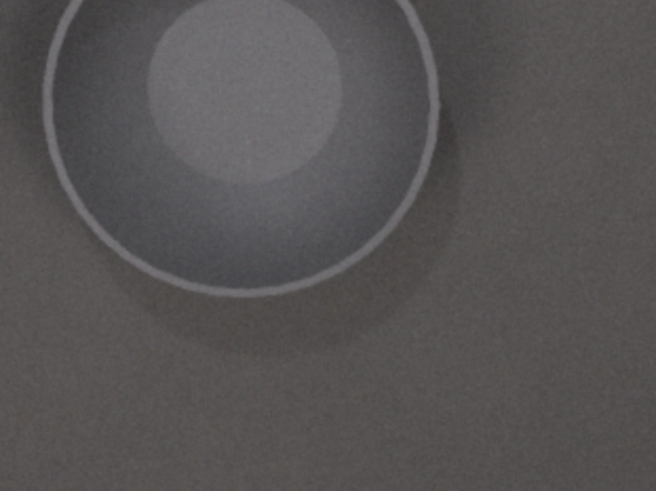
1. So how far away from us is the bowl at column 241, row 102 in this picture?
16.7 inches
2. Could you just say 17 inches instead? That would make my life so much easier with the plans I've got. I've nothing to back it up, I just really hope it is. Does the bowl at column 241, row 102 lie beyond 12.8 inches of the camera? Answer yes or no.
Yes
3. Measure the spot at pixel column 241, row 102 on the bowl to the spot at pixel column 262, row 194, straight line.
1.4 inches
